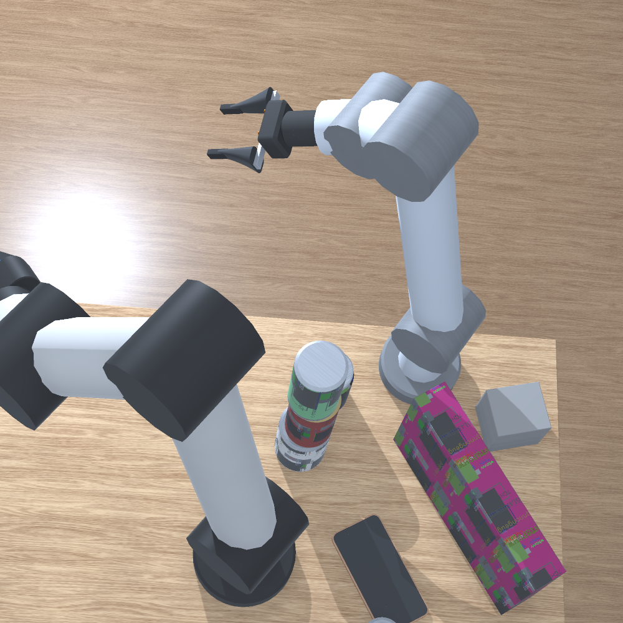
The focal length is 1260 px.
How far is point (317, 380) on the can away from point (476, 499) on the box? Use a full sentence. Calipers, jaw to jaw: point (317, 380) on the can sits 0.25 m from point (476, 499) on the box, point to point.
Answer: Measured in 3D, the distance from point (317, 380) on the can to point (476, 499) on the box is 0.25 m.
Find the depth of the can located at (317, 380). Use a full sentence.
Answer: Relative to the camera, the can located at (317, 380) sits at a depth of 1.26 m.
